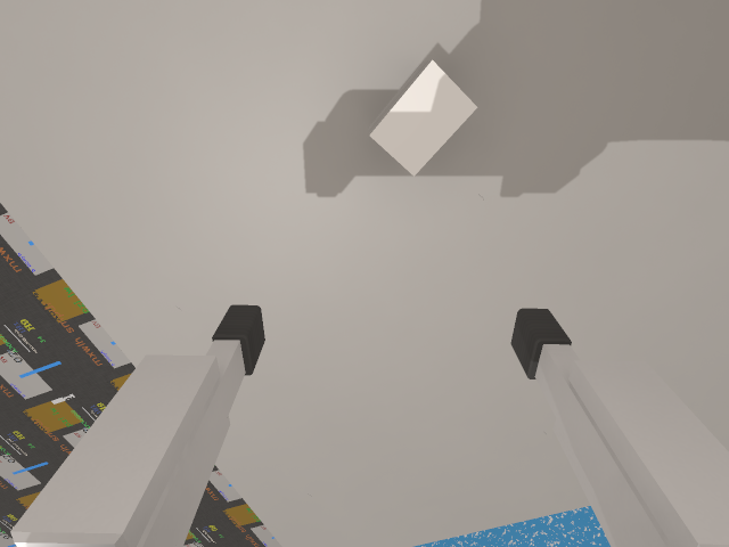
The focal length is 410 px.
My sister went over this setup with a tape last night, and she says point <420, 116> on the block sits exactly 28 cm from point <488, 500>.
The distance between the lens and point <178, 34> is 16.7 cm.
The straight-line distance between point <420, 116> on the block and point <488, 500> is 28 cm.
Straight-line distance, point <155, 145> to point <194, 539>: 211.7 cm.
